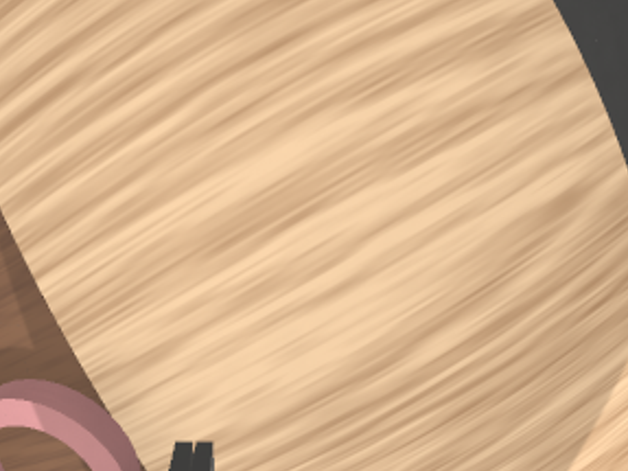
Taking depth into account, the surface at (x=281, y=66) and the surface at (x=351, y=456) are 19.9 cm apart.
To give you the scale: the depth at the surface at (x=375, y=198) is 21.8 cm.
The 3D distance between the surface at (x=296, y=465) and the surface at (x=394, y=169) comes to 15.7 cm.
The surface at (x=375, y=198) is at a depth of 21.8 cm.
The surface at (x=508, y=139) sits 22.1 cm from the camera.
